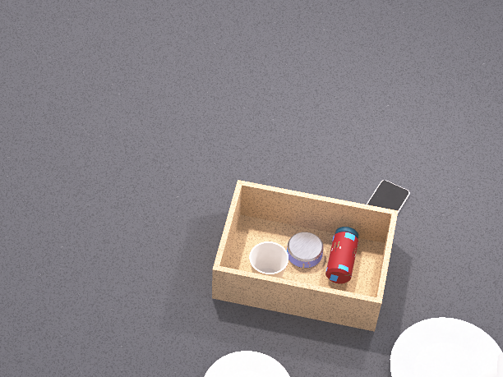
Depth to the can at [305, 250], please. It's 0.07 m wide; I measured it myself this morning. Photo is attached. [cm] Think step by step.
Physical size ≈ 7.0 cm, as given
Edges: (287, 249), (322, 249)
Size in the image = 322 - 287 = 35 px
Focal length ≈ 1180 px
Depth = focal length × physical size / size in the image = 1180 × 7.0 / 35 = 236.0 cm
